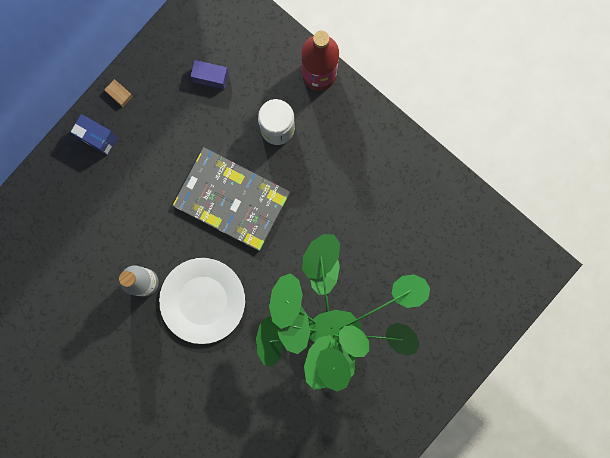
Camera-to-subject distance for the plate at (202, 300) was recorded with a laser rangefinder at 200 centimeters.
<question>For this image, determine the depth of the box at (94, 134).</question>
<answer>195 centimeters</answer>
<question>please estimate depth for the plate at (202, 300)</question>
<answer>200 centimeters</answer>
